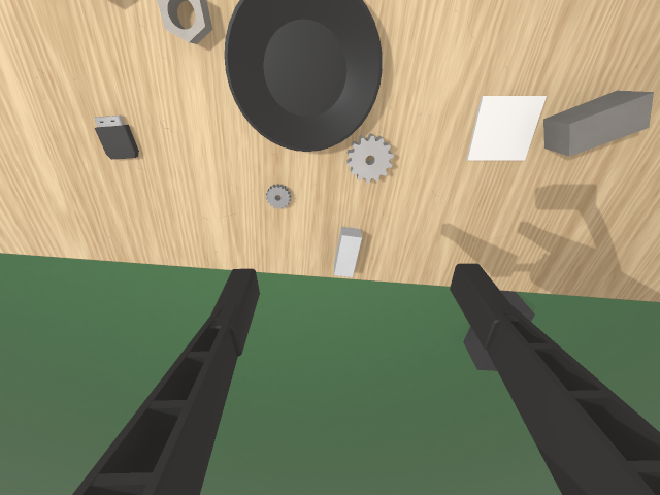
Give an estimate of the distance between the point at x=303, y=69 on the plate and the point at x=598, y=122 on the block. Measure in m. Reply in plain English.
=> The distance is about 0.306m.
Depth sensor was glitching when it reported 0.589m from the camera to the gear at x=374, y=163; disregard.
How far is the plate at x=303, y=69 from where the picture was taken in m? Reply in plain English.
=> Maybe 0.303m.
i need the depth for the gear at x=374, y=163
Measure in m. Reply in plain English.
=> It's about 0.339m away.
